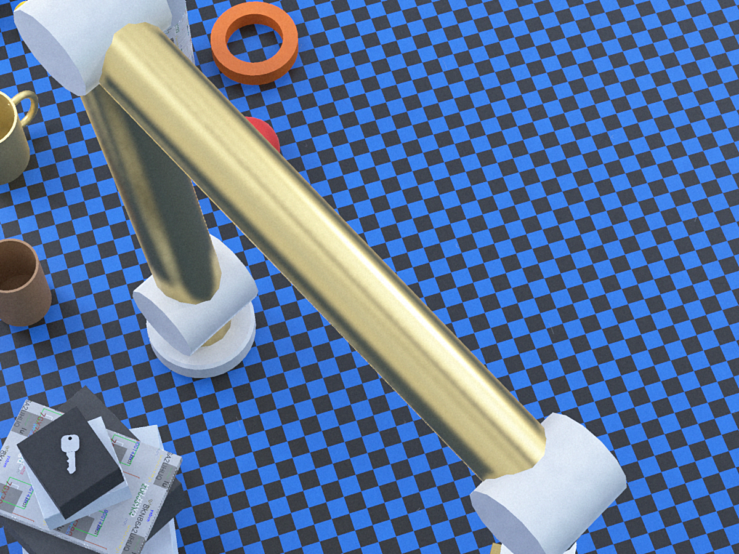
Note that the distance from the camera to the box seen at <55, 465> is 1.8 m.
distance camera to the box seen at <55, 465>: 1.8 m.
